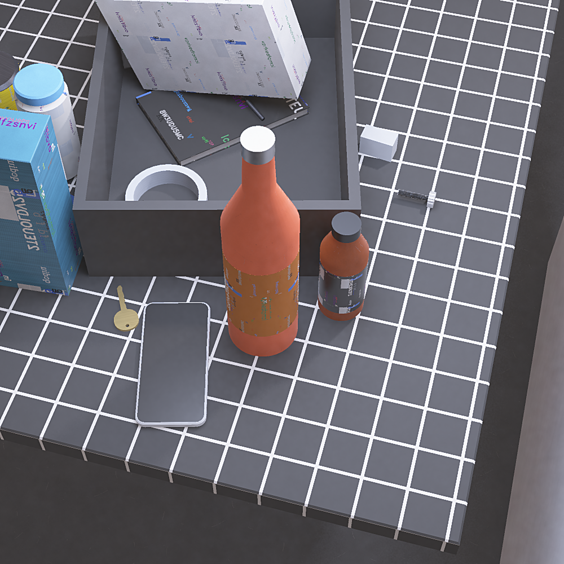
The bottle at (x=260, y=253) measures 73 millimeters across.
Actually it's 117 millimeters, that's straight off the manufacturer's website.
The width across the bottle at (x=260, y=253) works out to 117 millimeters.
